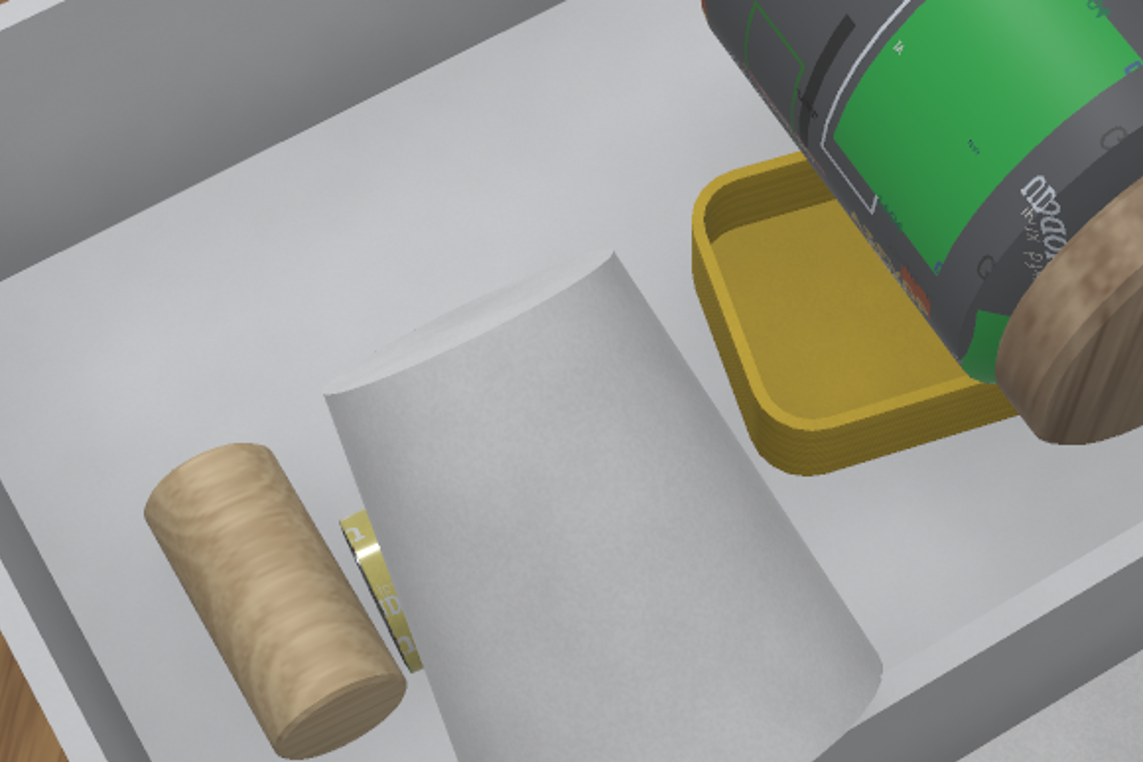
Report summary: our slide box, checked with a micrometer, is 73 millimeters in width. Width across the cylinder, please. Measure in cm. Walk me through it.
Depth: about 40.5 cm
Opposite edges: (211, 635), (335, 562)
Apparent size = sqrt((335 - 211)^2 + (635 - 562)^2) = 144 px
Focal length: about 2120 px
Physical size = depth * apparent size / focal length = 40.5 * 144 / 2120 = 2.8 cm
